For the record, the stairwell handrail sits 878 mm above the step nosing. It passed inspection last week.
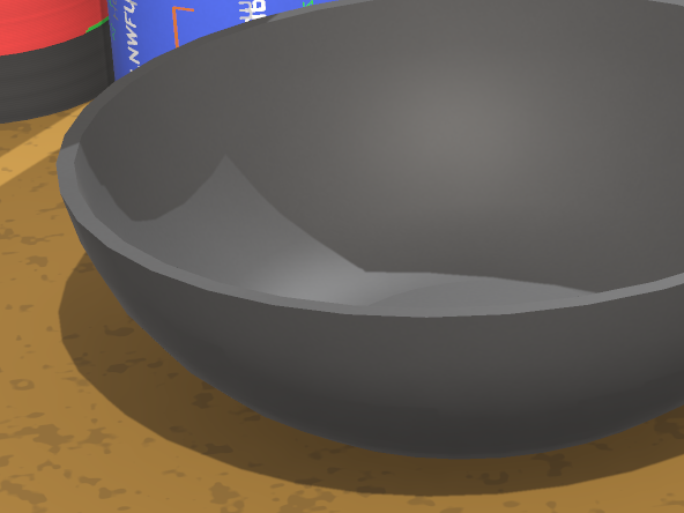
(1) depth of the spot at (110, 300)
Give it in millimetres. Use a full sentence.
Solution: The range from the camera to the spot at (110, 300) is 583 mm.
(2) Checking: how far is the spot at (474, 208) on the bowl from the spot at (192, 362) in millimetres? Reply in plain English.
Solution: Straight-line distance, the spot at (474, 208) on the bowl to the spot at (192, 362): 97 mm.
